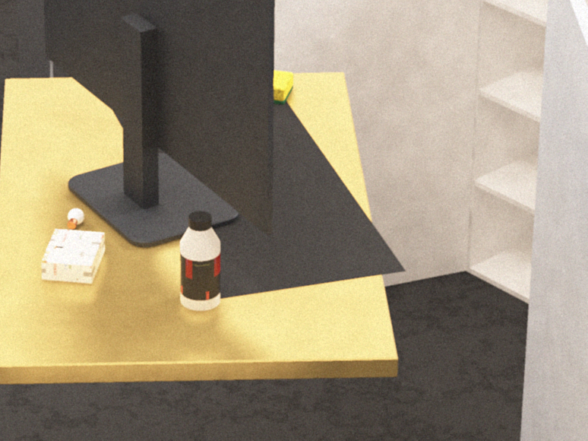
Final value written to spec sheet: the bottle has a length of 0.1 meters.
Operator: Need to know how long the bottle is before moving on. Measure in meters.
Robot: 0.1 meters
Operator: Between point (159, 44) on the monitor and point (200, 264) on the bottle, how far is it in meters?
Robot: 0.25 meters
